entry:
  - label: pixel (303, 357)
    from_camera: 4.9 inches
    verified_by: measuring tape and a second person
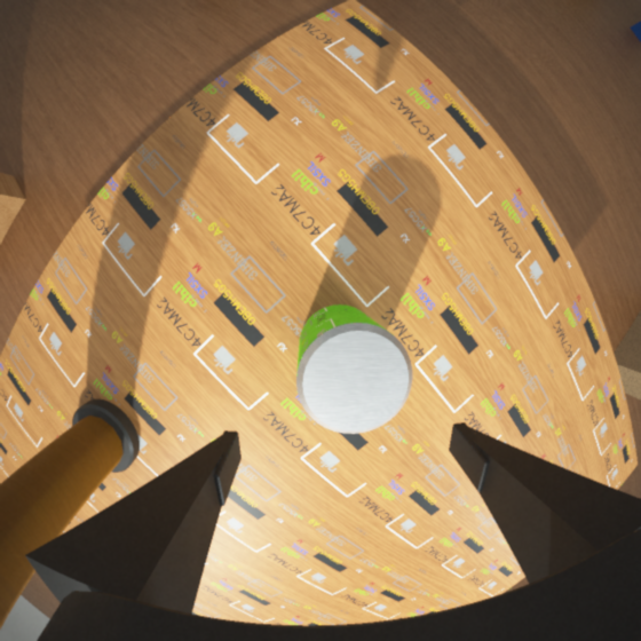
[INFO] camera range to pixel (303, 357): 4.9 inches
